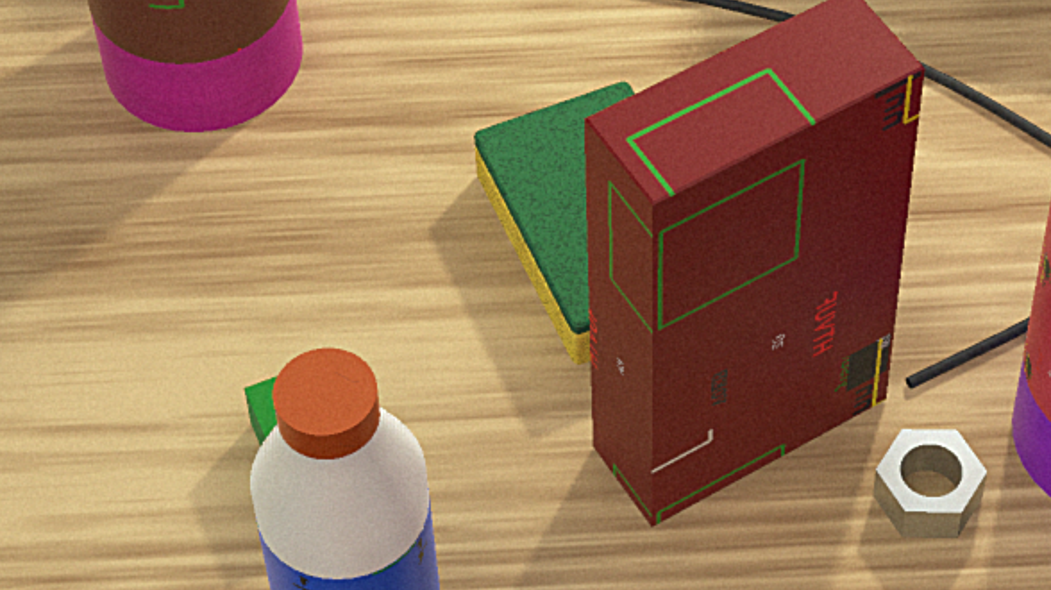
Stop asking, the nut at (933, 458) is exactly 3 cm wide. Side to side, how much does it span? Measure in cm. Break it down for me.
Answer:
Actual span ≈ 3.0 cm (your figure)
No estimate is needed, so the answer is 3.0 cm.
